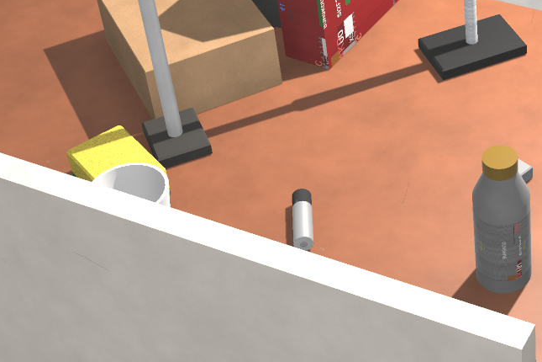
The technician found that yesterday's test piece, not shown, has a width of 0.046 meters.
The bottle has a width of 0.048 meters.
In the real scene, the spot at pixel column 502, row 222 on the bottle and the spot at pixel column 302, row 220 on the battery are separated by 0.211 meters, point to point.
